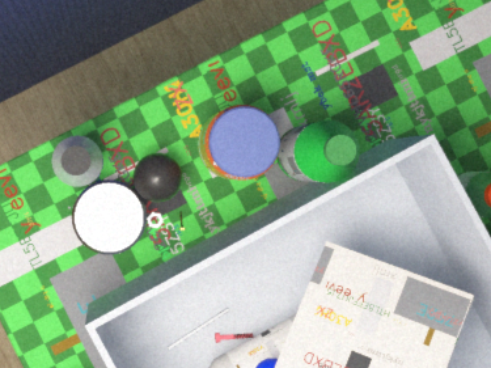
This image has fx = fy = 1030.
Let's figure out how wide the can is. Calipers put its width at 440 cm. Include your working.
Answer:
440 cm can't be right, so I'll go by the picture.
Distance from the camera ~ 116.3 cm
Edge pixels: (72, 217), (145, 217)
Size in pixels = 145 - 72 = 73 px
Physical size = distance from the camera * size in pixels / focal length = 116.3 * 73 / 1030 = 8.2 cm
